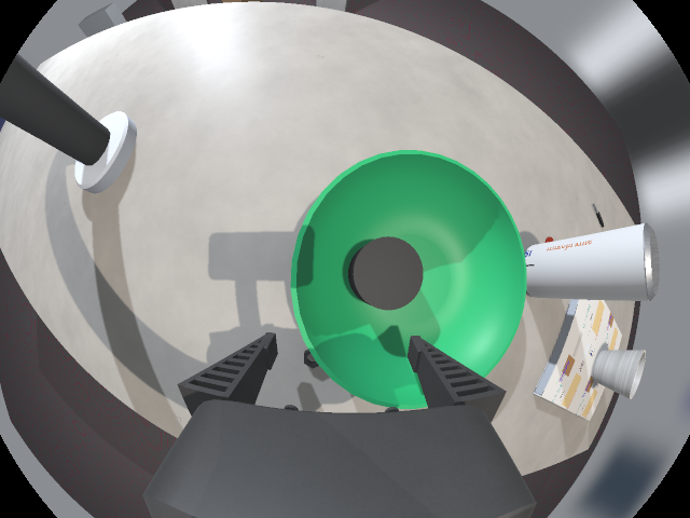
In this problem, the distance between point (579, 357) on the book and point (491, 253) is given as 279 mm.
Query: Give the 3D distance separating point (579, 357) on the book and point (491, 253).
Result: 279 mm
